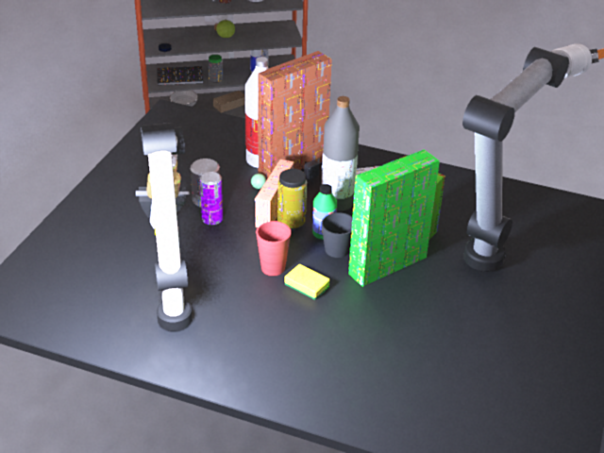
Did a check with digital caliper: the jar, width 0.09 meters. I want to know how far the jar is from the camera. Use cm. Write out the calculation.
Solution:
Real size = 9.0 cm, as given
Edges: (277, 198), (306, 198)
Size in the image = 306 - 277 = 29 px
Focal length: about 960 px
Distance from the camera = focal length * real size / size in the image = 960 * 9.0 / 29 = 297.9 cm
